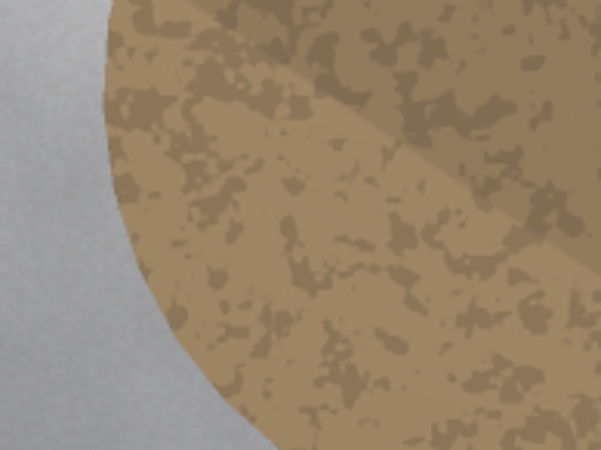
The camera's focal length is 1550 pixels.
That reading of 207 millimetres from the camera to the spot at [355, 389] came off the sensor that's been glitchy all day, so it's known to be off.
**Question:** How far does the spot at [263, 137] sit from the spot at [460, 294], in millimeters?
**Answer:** ~25 millimetres

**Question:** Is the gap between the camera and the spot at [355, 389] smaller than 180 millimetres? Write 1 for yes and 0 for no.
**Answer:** 1

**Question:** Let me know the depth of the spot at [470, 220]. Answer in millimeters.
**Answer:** ~148 millimetres

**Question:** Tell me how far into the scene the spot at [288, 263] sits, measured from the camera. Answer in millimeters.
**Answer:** ~149 millimetres

